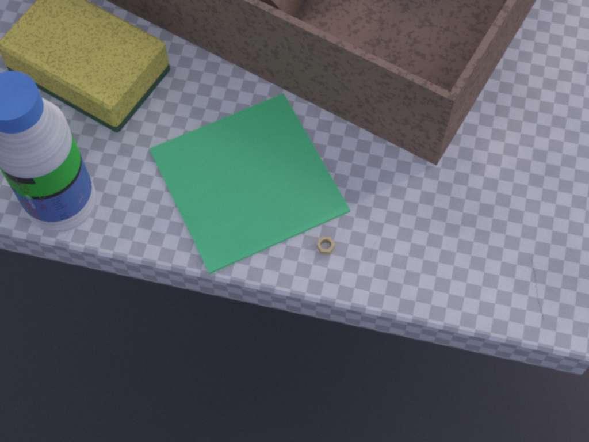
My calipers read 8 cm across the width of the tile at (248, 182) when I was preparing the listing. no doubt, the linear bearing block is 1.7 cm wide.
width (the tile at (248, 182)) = 8 cm.
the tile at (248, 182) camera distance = 50 cm.
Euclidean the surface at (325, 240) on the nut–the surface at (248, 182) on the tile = 5 cm.
